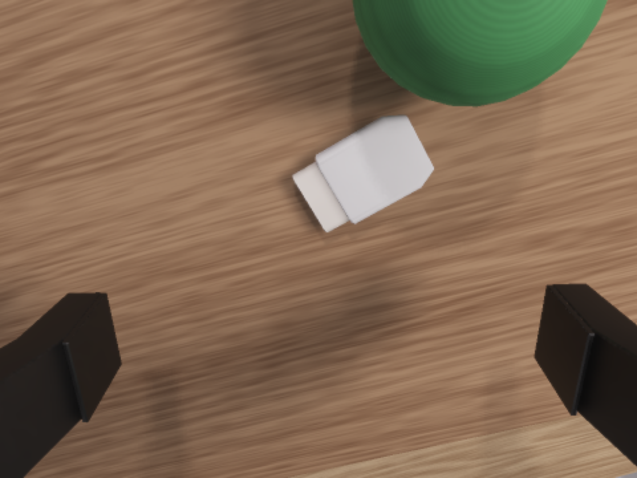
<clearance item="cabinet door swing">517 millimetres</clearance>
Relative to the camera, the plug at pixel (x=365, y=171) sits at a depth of 153 millimetres.
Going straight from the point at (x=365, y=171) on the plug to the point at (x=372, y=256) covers 31 millimetres.
